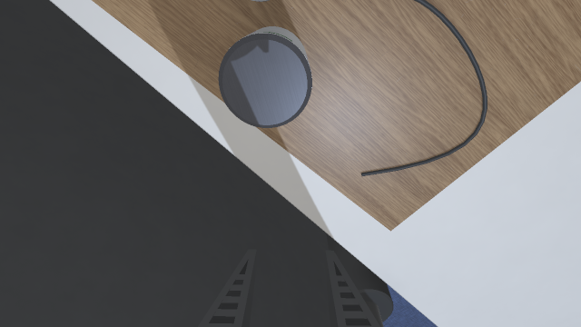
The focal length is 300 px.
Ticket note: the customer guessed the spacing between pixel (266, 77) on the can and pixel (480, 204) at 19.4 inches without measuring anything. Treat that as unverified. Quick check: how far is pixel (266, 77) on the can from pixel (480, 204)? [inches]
14 inches.
